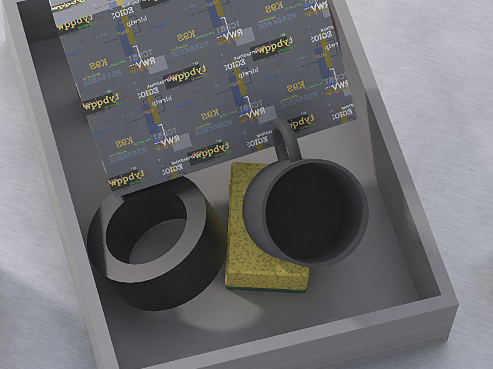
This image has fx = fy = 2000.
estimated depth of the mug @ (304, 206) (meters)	1.7
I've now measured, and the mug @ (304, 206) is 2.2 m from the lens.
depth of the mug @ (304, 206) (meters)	2.2
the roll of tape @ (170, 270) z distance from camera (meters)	2.1
